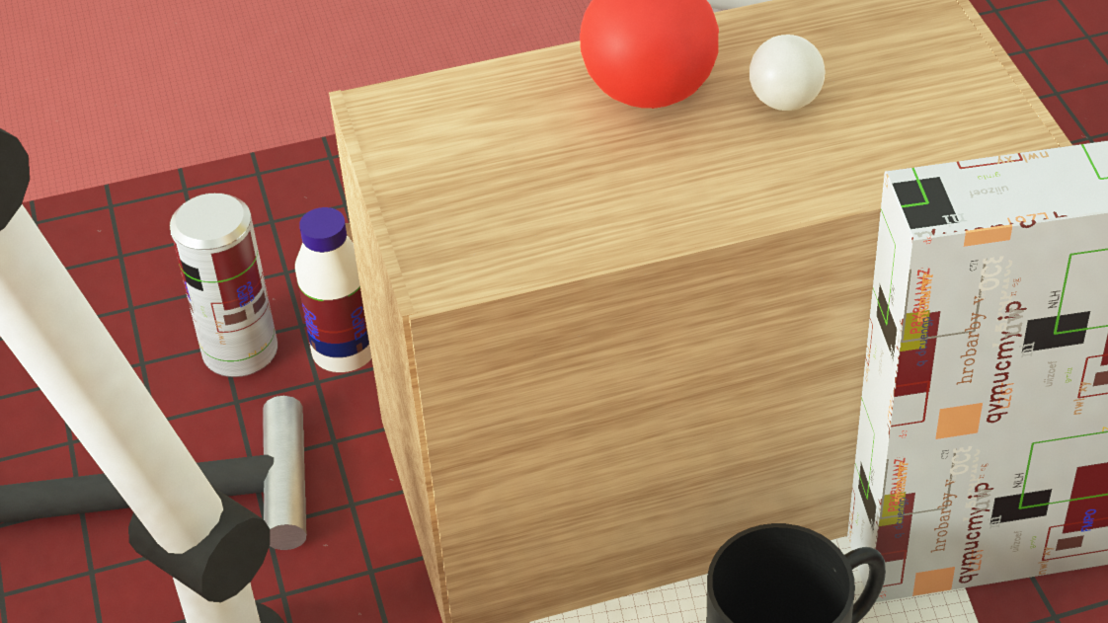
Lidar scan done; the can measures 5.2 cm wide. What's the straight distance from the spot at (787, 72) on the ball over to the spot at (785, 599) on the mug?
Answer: About 32.5 cm.
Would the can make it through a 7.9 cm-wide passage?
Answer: Yep.
